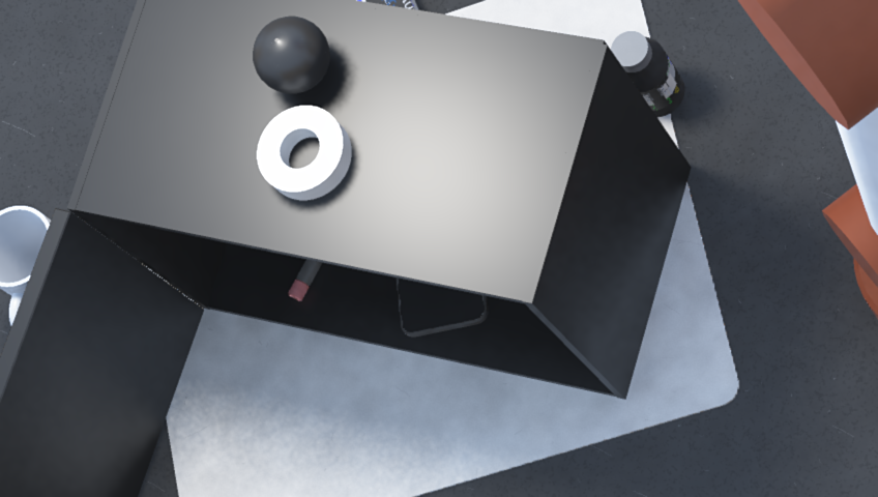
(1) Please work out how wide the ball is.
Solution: Approximately 0.06 m.
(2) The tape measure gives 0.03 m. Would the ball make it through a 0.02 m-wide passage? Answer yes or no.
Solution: No.
